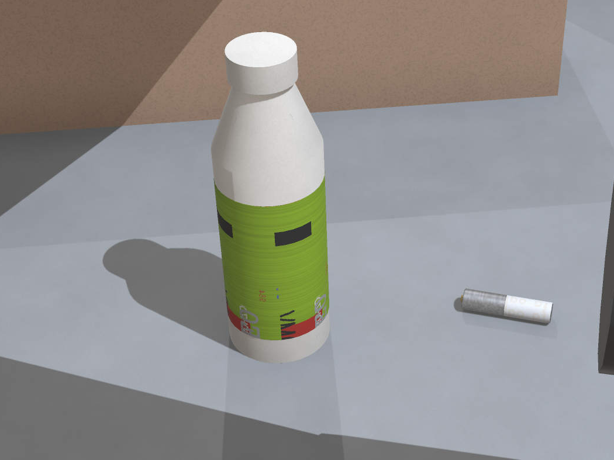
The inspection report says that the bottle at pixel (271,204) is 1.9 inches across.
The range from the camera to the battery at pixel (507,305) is 23.5 inches.
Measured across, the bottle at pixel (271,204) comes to 1.9 inches.
